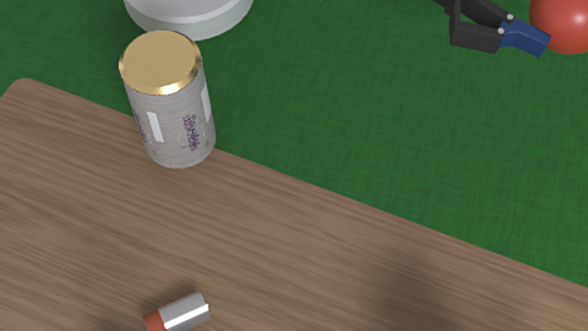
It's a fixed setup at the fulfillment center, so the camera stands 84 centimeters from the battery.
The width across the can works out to 8 centimeters.
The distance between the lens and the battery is 84 centimeters.
